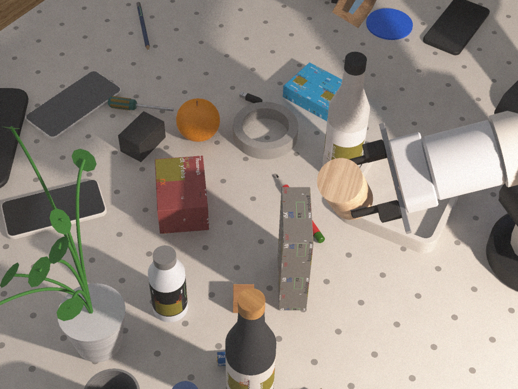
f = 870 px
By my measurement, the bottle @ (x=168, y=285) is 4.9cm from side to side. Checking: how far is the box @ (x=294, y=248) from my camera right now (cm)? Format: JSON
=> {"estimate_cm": 111.9}
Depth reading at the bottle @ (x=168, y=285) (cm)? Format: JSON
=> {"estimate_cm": 115.1}
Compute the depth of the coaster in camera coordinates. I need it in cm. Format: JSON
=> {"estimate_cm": 163.5}
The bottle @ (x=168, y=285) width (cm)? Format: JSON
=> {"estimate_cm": 4.9}
